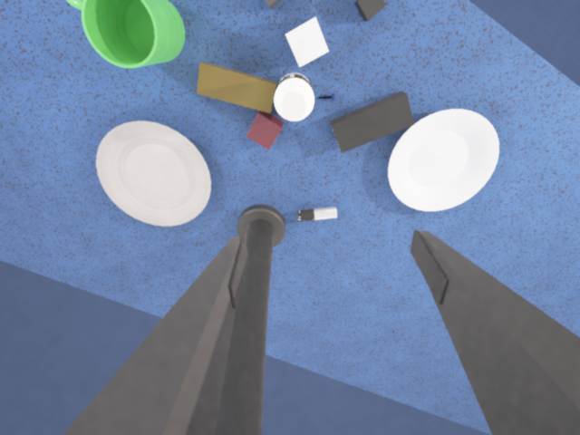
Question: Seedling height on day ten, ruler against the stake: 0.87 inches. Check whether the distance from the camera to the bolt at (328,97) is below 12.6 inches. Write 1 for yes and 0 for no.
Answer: 0

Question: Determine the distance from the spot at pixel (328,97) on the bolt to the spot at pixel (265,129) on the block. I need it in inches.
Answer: 4.2 inches

